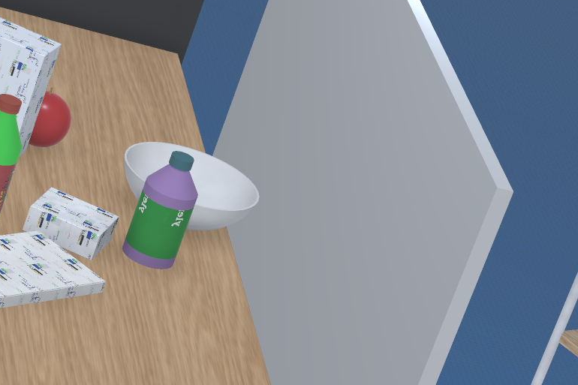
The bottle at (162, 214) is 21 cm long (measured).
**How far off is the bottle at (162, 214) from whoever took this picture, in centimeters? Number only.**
527

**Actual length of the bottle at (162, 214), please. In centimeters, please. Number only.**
21

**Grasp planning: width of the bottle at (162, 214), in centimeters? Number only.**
9

